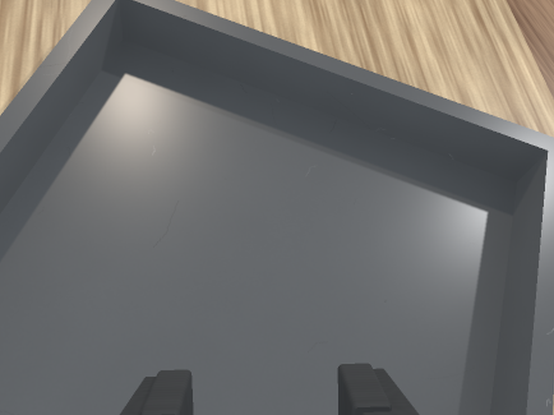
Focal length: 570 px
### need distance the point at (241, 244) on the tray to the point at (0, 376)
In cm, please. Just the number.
7.5

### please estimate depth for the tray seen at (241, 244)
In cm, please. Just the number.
17.7

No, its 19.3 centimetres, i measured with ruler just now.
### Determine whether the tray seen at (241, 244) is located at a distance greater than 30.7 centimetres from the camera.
no

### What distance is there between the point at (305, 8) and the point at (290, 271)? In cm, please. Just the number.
13.5

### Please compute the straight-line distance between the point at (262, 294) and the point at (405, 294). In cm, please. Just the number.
4.9

